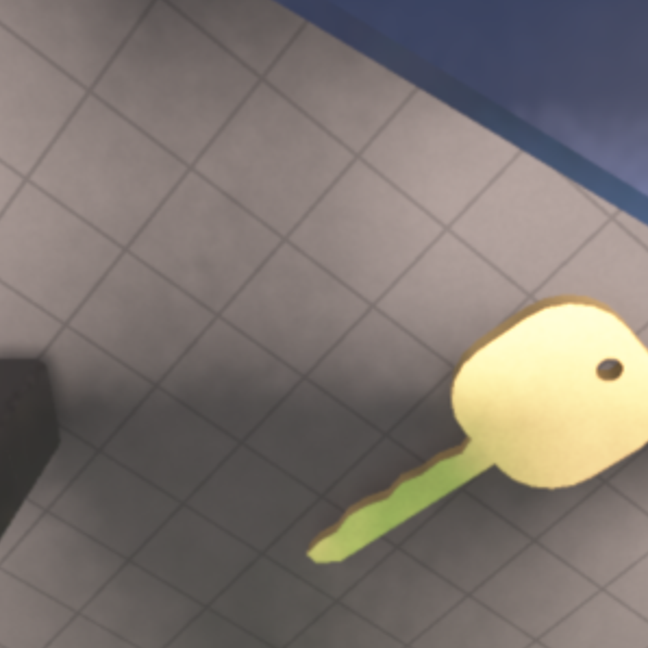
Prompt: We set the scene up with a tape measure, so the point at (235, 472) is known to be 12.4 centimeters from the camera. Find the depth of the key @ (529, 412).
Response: ~11 centimeters

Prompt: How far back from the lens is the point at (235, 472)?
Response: 12.4 centimeters

